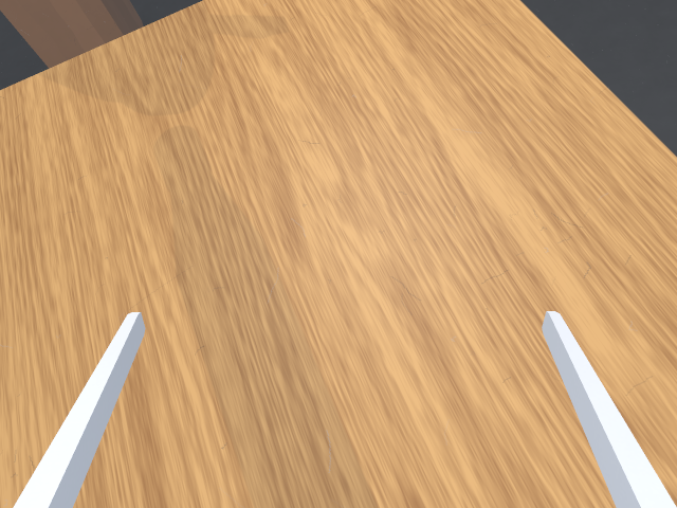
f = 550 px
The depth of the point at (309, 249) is 34 cm.
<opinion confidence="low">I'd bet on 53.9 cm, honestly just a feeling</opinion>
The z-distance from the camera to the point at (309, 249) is 34 cm.
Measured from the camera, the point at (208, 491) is 28.2 cm away.
